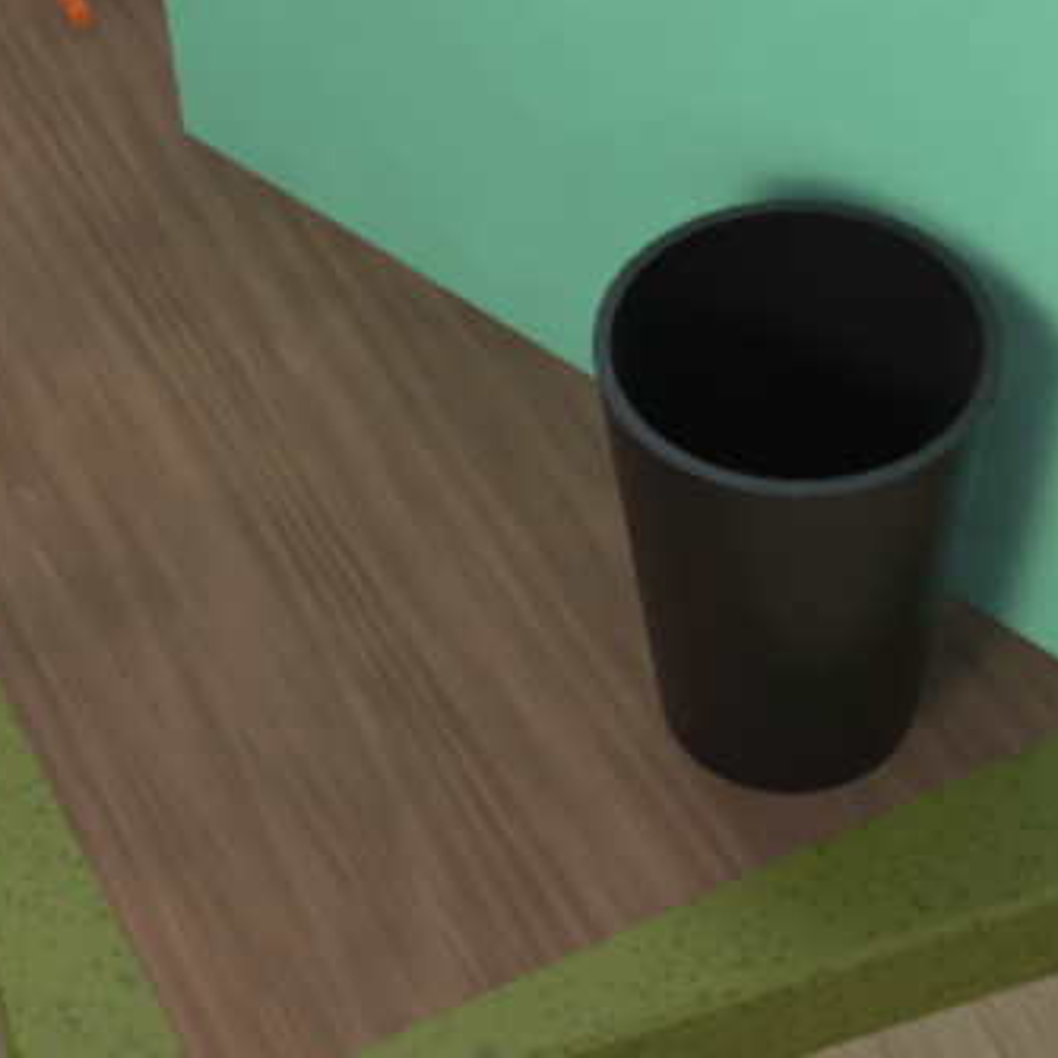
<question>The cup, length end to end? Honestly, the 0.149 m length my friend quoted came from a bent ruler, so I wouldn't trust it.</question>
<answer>0.112 m</answer>
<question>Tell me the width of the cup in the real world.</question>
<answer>0.065 m</answer>
